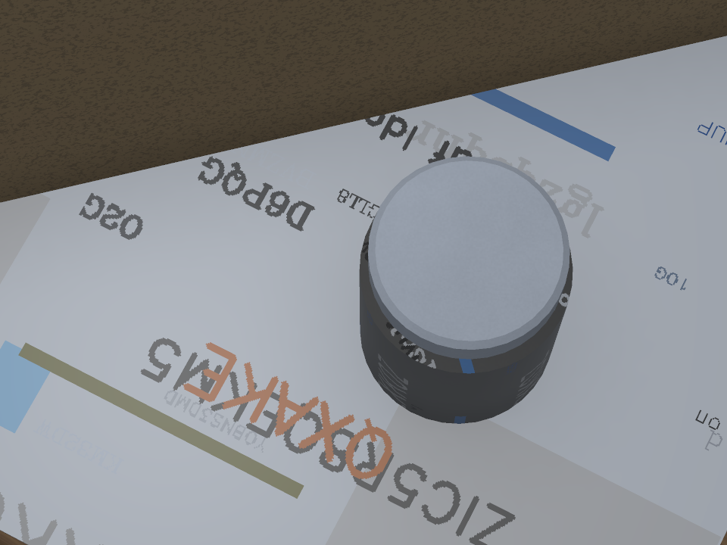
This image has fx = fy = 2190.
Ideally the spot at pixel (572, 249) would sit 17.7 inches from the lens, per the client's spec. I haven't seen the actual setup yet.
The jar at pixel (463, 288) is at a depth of 24.1 inches.
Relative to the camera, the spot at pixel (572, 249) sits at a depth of 28.2 inches.
